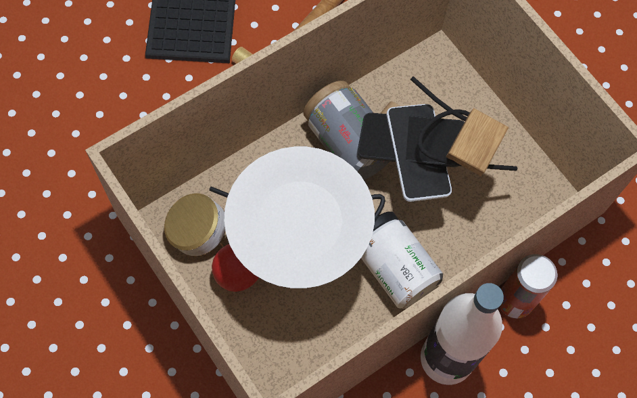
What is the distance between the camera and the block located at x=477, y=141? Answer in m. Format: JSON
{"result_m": 1.237}
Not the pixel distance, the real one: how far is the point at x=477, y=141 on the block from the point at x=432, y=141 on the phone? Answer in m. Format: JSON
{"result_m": 0.076}
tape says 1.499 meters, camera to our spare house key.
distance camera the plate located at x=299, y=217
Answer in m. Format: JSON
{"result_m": 1.214}
